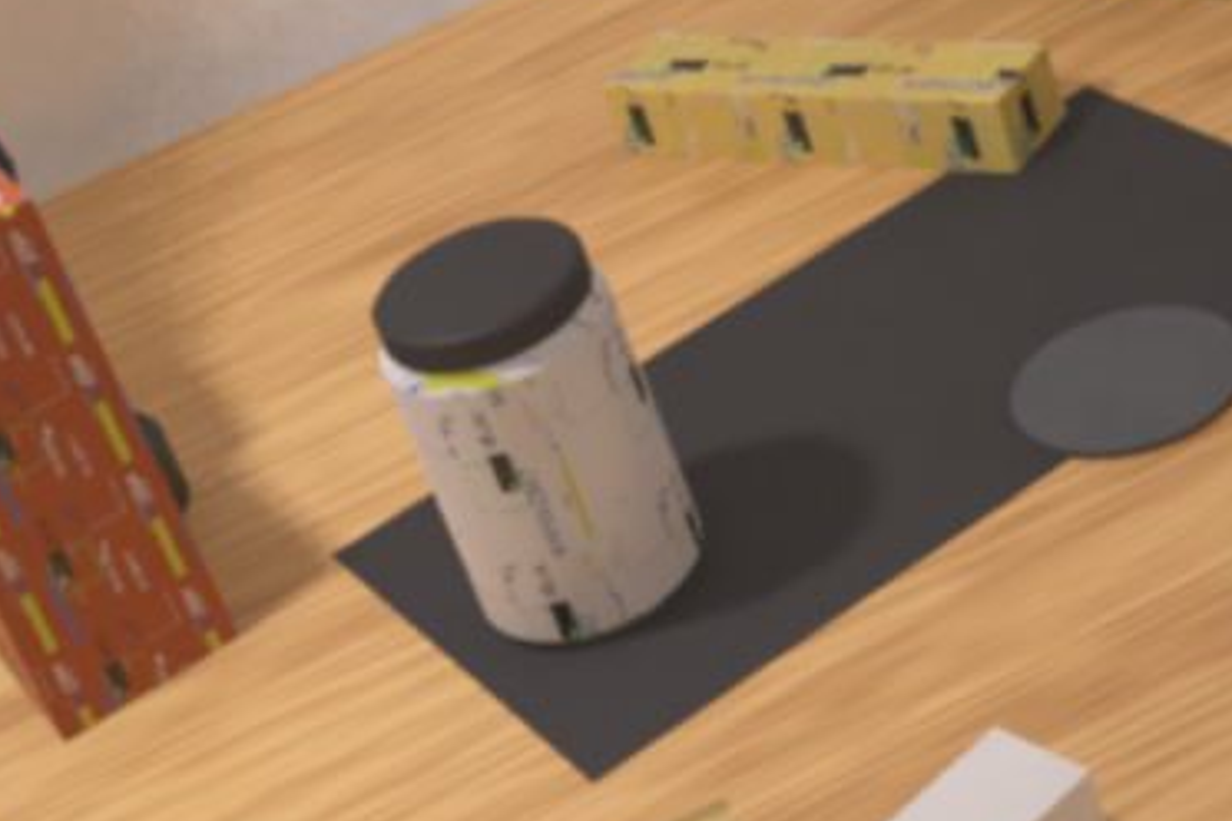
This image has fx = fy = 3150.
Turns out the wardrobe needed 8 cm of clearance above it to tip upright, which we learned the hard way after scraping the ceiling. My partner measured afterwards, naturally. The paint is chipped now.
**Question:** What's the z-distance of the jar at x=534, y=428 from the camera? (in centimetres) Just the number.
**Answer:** 104.2

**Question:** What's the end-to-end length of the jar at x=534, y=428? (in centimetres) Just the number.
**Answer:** 14.5

